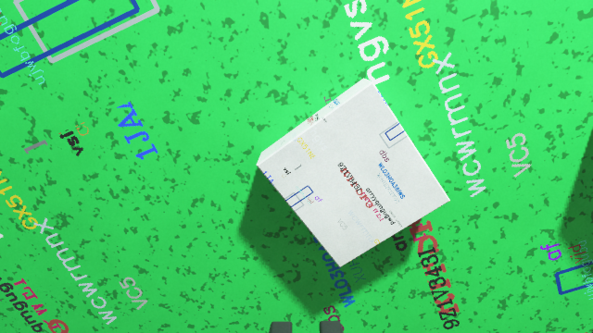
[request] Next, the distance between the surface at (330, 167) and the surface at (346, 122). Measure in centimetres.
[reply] 2.6 cm
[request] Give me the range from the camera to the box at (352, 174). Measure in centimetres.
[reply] 18.4 cm
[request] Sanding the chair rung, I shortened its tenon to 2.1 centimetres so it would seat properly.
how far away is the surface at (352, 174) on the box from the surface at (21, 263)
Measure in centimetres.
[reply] 23.7 cm
